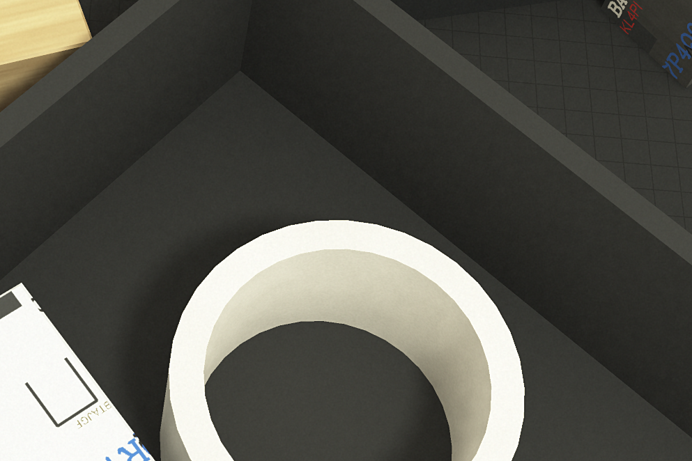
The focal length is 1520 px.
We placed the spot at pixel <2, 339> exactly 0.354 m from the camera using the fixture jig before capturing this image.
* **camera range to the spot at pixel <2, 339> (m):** 0.354
